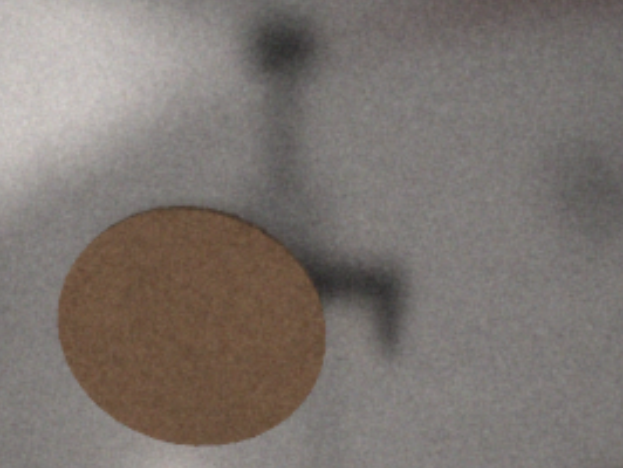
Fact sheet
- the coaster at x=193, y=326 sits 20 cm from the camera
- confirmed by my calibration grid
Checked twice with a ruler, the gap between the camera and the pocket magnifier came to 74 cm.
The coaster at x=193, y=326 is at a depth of 20 cm.
